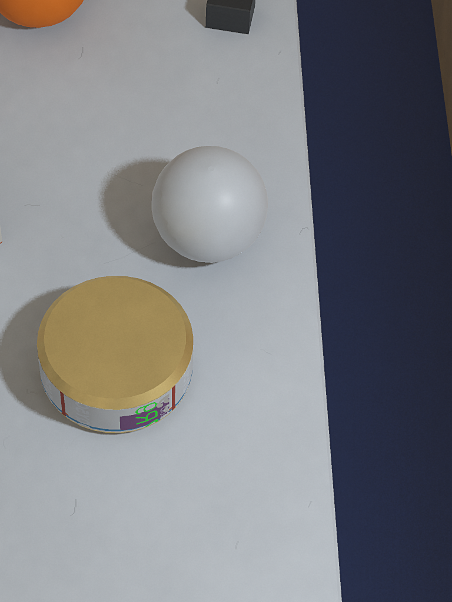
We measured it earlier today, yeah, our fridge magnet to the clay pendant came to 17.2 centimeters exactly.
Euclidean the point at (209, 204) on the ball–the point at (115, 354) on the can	10 centimeters
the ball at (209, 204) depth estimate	94.3 centimeters
